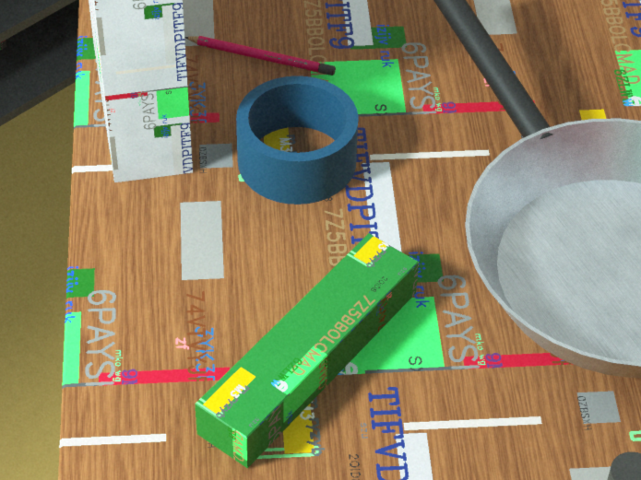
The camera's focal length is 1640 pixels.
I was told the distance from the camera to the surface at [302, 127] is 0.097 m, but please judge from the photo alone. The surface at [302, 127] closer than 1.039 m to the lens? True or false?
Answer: false
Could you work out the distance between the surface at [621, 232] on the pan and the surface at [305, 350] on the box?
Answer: roughly 0.28 m
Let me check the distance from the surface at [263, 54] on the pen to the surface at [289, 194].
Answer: roughly 0.165 m
